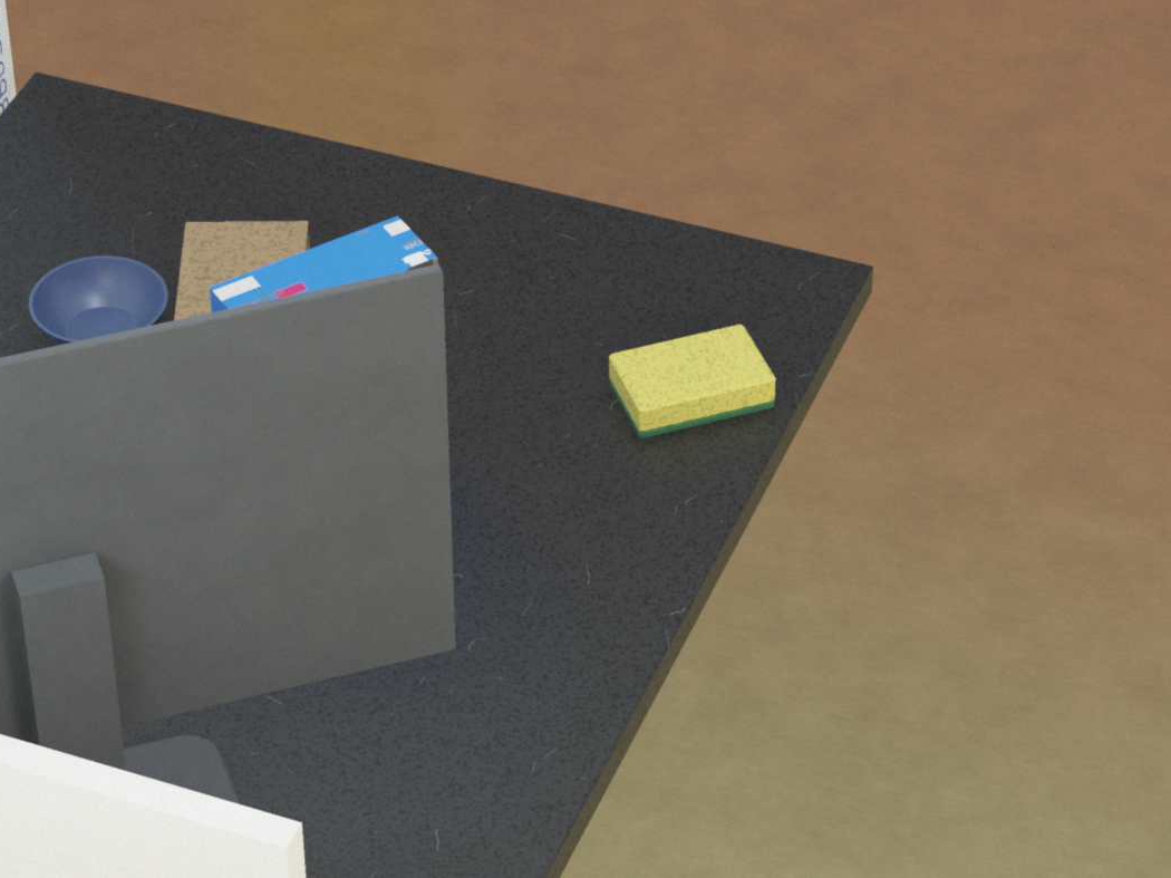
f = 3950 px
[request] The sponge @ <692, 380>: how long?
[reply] Roughly 0.4ft at its longest.
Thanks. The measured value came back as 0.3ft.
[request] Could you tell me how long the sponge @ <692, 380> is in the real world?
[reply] 0.3ft end to end.
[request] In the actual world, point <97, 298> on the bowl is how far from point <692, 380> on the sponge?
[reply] It comes to 1.3ft.
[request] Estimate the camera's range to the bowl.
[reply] The camera is 8.1ft from the bowl.
